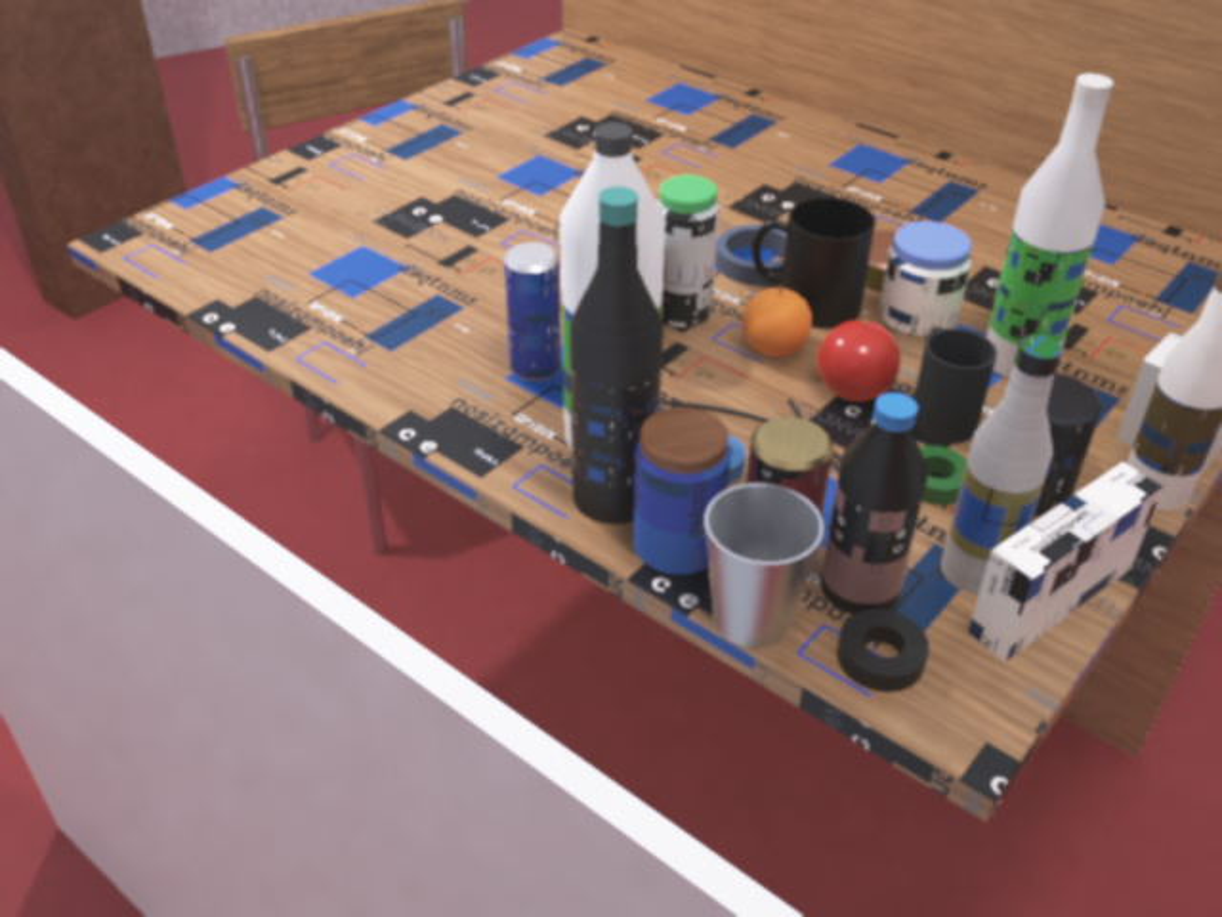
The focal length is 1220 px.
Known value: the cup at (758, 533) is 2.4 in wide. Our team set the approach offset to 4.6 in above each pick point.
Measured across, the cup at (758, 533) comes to 2.4 in.
